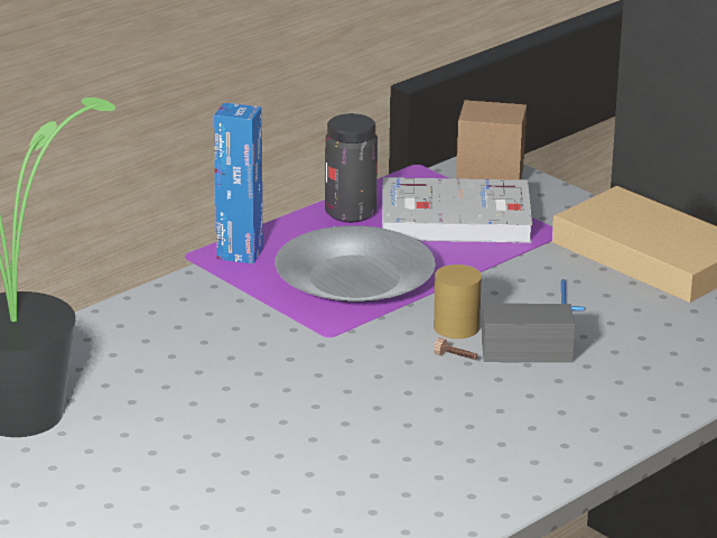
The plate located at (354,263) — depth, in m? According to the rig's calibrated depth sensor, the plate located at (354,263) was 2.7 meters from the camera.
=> 2.7
